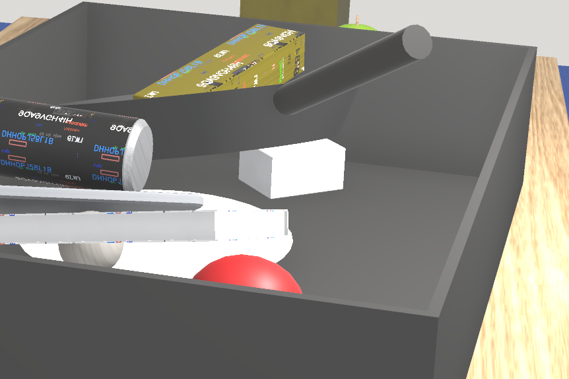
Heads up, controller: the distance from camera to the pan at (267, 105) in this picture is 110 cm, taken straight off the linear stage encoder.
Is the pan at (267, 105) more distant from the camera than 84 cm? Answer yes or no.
yes

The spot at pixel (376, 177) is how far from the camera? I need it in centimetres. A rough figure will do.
132 cm

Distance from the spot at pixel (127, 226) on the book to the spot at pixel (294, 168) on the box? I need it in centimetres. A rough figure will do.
41 cm

